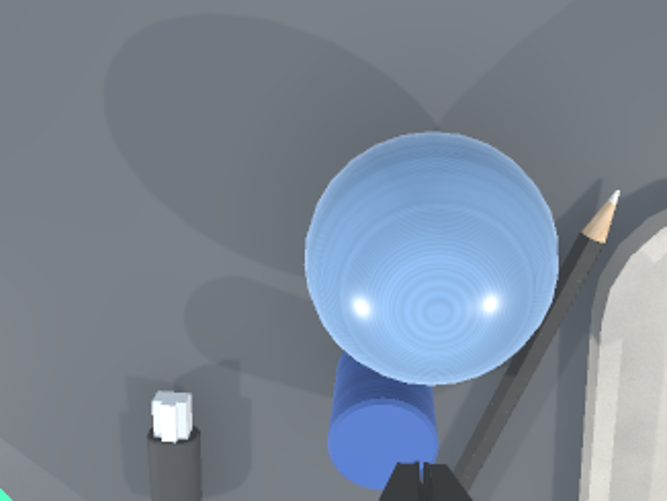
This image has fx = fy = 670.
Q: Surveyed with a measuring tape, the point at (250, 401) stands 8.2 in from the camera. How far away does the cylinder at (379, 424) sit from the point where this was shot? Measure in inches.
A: 6.5 in
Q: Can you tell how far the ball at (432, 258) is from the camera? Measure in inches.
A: 5 in
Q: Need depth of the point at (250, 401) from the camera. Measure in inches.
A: 8.2 in
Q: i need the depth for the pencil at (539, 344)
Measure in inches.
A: 7.3 in
